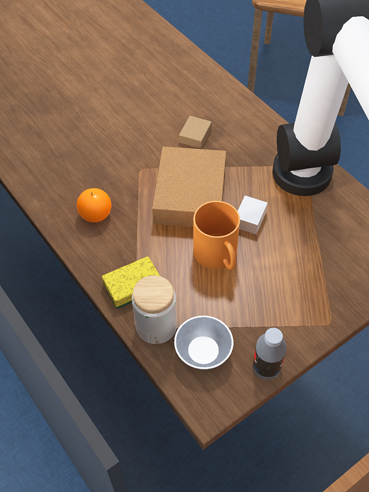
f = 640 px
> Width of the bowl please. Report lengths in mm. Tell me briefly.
For the bowl, the width is 106 mm.
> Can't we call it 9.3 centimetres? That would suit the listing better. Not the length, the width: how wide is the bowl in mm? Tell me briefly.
The bowl has a width of 106 mm.
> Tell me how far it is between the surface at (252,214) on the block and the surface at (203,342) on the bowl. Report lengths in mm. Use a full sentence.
A string stretched from the surface at (252,214) on the block to the surface at (203,342) on the bowl would measure 307 mm.
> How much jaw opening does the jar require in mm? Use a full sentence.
The physical width of the jar comes out to 77 mm.
